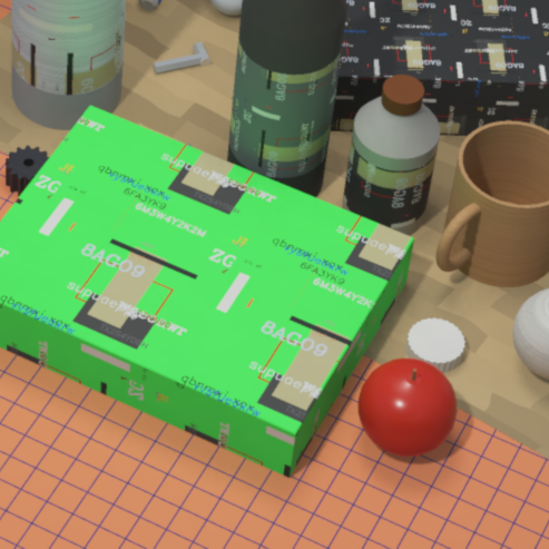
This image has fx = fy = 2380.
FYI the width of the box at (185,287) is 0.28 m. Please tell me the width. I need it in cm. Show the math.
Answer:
True span = 28.0 cm (given)
There's nothing to calculate: the width is 28.0 cm.
